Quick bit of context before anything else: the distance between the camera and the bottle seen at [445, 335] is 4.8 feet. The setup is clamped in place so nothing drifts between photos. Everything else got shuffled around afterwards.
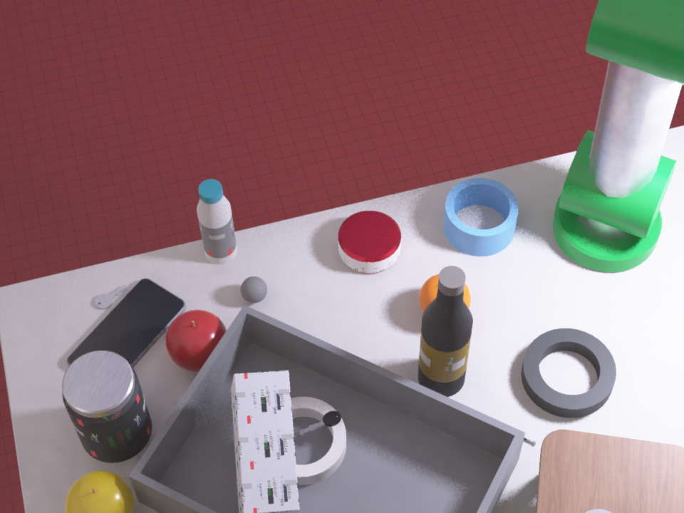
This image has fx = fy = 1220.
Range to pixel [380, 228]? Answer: 5.6 feet.
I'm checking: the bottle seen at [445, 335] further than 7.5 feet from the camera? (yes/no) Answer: No.
